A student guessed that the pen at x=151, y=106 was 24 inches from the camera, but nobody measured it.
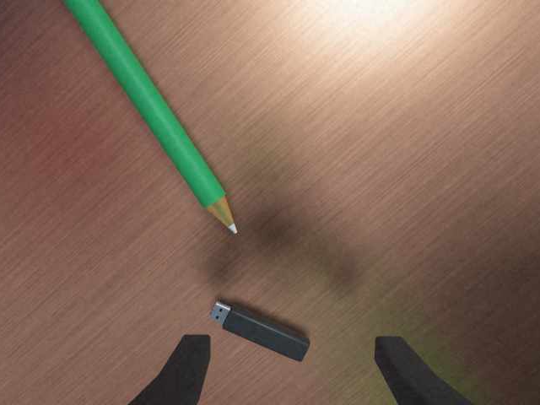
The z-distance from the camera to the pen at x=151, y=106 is 5 inches.
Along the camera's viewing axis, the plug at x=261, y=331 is 6 inches out.
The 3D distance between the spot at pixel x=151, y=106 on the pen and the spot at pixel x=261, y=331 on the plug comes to 4 inches.
